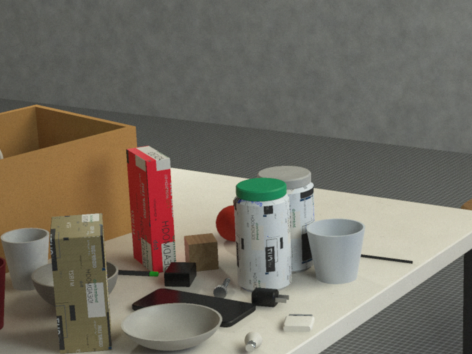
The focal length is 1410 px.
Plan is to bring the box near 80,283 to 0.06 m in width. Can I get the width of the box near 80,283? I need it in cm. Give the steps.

Depth ~ 176.9 cm
Edges: (53, 285), (107, 281)
Span in pixels = sqrt((107 - 53)**2 + (285 - 281)**2) = 54 px
Physical span = depth * span in pixels / focal length = 176.9 * 54 / 1410 = 6.8 cm
